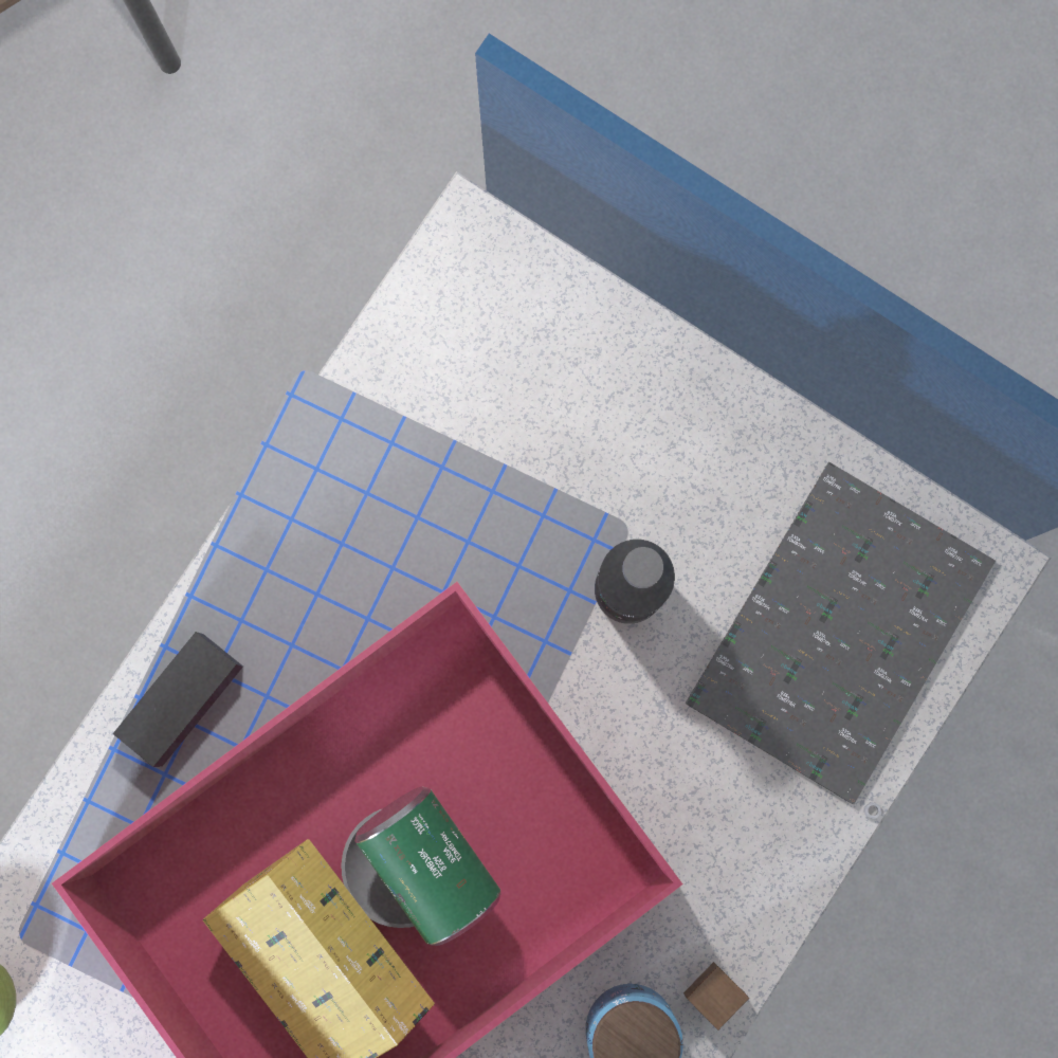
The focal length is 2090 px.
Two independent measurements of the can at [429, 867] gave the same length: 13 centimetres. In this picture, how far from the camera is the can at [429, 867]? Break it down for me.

Real size ≈ 13.0 cm (as stated)
Edge pixels: (387, 807), (471, 927)
Apparent size = sqrt((471 - 387)^2 + (927 - 807)^2) = 146 px
Depth = focal length * real size / apparent size = 2090 * 13.0 / 146 = 186.1 cm
